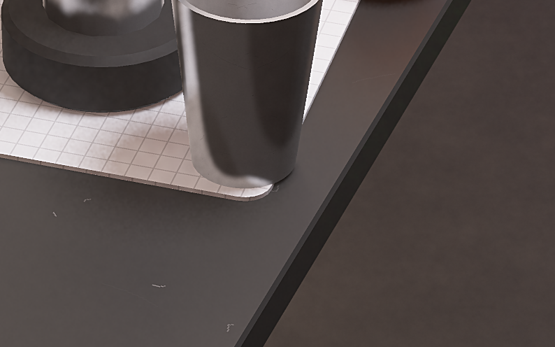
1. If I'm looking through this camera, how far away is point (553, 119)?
9.6ft
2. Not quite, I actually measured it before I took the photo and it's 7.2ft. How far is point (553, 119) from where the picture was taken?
7.2ft
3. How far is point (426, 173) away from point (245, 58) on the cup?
3.7ft
